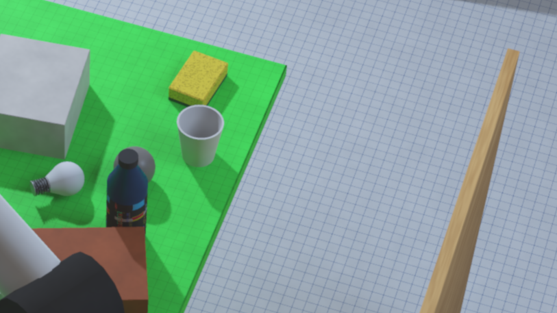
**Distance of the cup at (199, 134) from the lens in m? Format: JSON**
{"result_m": 3.41}

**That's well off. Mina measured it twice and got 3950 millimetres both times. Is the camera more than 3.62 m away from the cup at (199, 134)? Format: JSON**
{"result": true}

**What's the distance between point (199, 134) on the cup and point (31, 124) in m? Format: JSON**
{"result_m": 0.32}

